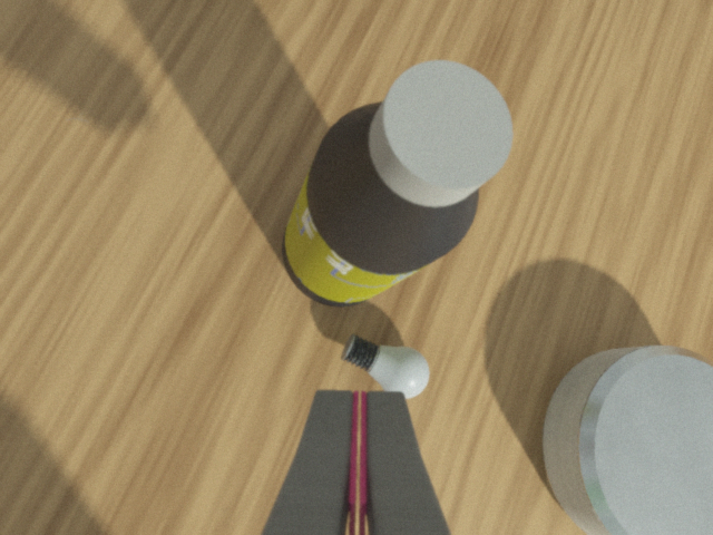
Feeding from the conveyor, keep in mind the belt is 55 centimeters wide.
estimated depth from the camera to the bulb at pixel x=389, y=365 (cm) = 23
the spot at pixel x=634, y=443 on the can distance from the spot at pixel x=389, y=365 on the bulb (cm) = 10
